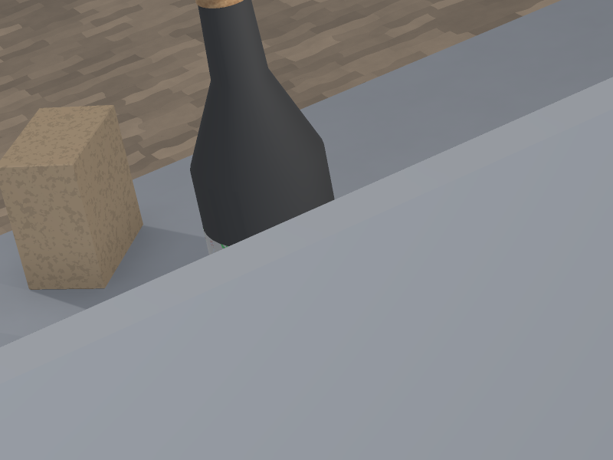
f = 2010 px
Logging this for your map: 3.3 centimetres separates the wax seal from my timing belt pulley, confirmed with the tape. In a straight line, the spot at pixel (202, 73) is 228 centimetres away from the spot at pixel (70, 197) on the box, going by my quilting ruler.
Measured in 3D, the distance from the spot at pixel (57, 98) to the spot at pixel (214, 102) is 259 centimetres.
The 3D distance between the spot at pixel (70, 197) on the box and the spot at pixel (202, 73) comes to 228 centimetres.
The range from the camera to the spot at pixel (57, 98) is 364 centimetres.
